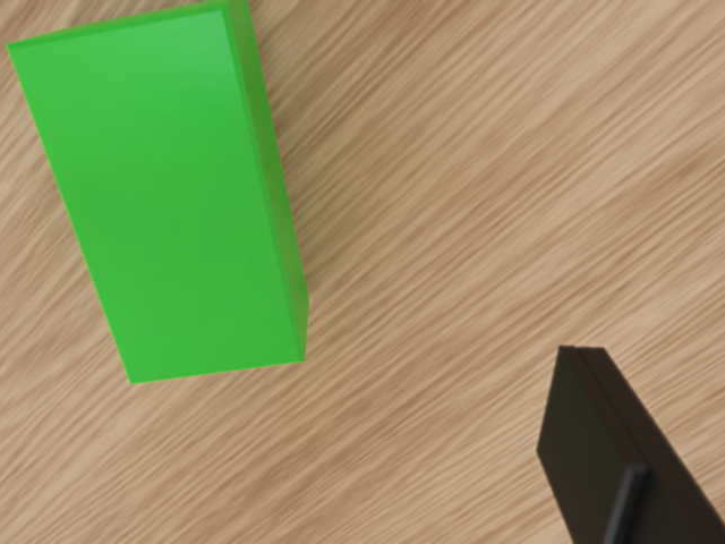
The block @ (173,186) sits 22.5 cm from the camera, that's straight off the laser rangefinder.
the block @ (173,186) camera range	22.5 cm.
